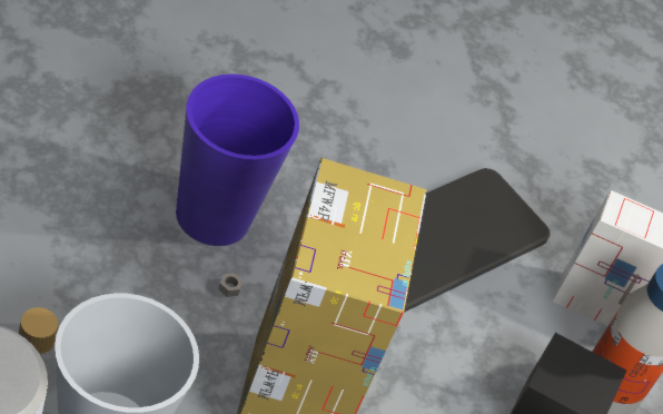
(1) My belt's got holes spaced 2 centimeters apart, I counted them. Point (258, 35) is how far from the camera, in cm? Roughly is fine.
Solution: 119
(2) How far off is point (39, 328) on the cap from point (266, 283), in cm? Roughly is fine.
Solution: 16
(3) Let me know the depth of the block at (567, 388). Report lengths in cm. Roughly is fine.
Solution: 98
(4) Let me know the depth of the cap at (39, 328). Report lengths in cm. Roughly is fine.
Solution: 96
